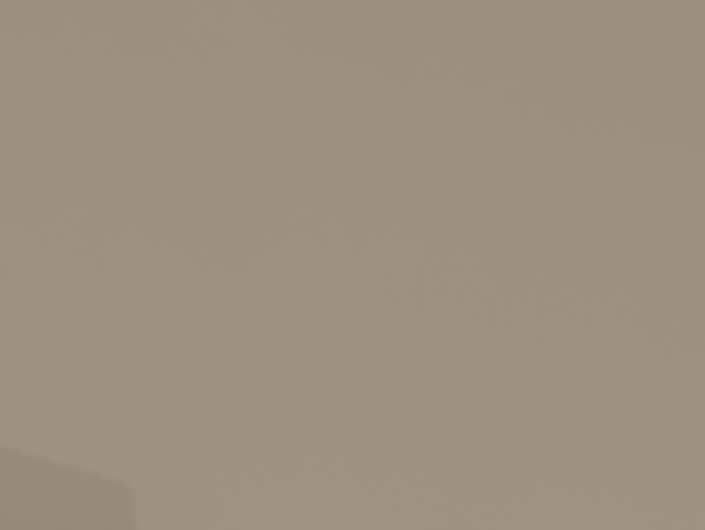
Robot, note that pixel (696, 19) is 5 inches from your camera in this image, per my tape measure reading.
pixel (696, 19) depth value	5 inches.
